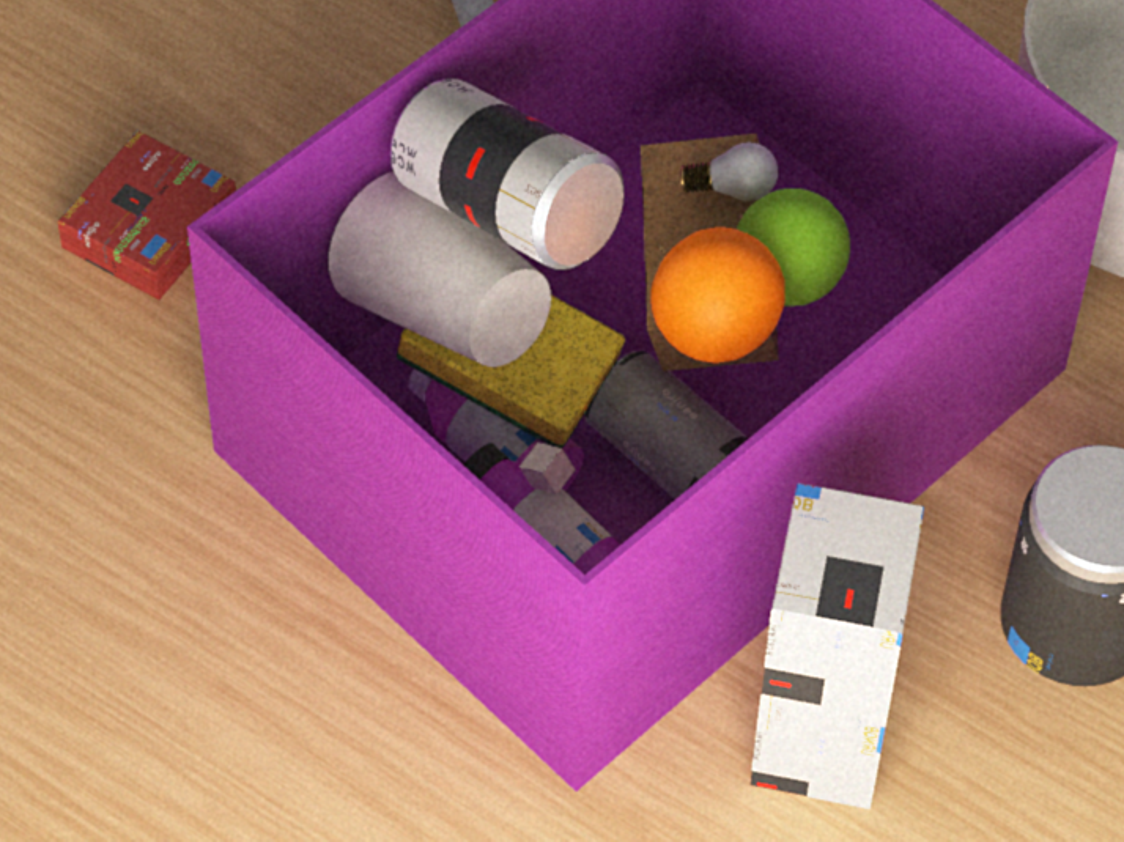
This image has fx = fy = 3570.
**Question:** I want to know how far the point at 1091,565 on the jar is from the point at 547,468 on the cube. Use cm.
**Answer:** 30 cm

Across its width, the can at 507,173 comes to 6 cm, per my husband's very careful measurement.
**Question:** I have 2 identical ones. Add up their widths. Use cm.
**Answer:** 12 cm

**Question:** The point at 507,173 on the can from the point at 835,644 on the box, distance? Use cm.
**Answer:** 28 cm

